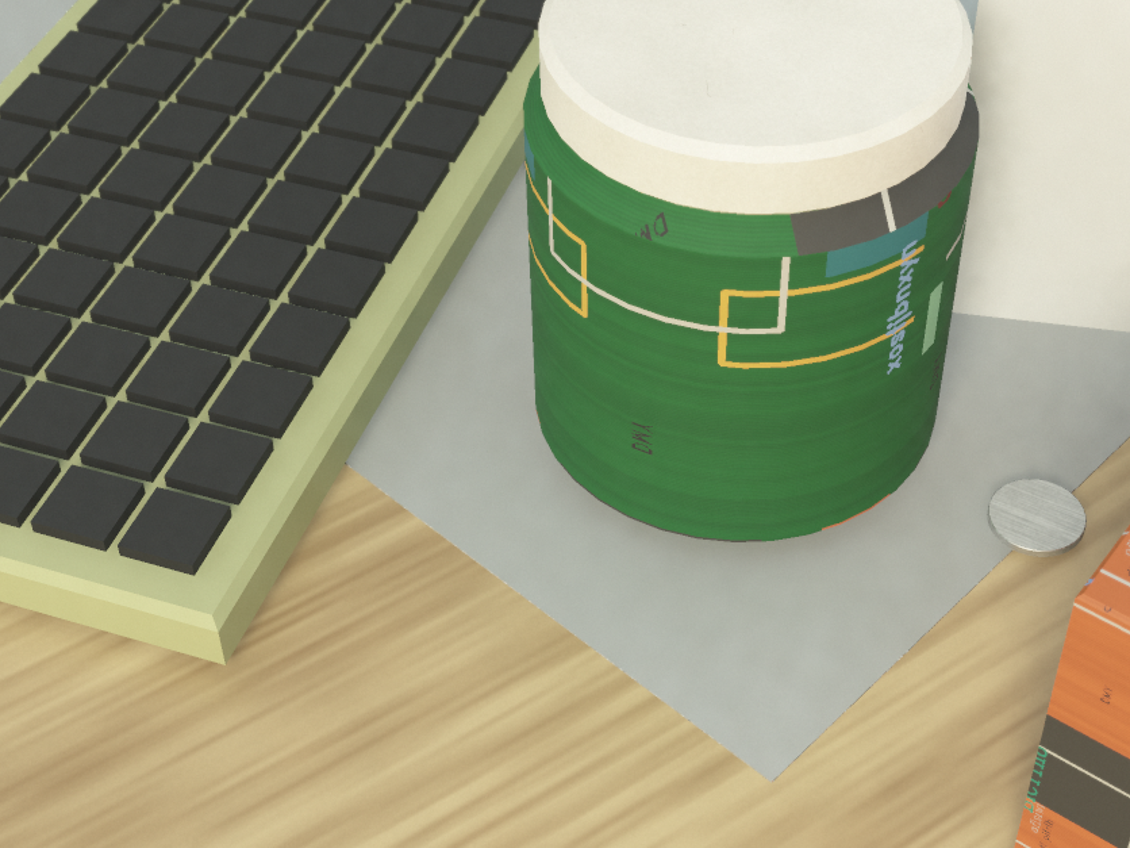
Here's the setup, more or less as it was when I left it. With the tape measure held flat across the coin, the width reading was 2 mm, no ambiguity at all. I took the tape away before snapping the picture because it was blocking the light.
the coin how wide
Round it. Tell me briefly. Roughly 2 cm. The 2 mm figure must have the wrong number or unit.
